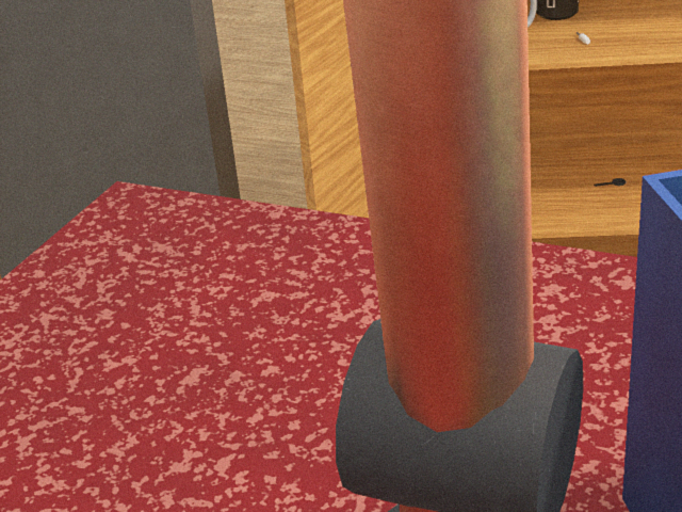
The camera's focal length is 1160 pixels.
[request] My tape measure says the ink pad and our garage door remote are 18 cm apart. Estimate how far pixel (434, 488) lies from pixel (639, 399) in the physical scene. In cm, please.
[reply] Around 16 cm, point to point.
